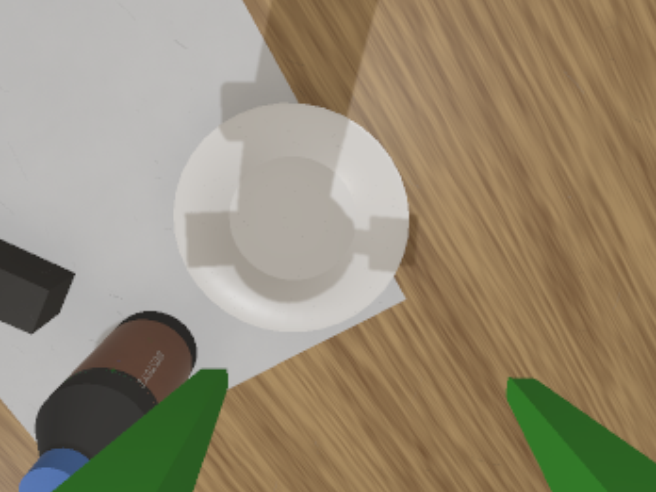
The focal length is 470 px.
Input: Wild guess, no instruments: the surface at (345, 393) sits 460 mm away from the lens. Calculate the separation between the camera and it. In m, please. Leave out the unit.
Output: 0.37
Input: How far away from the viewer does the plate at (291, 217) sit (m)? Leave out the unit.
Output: 0.326
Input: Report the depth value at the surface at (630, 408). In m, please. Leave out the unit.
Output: 0.374
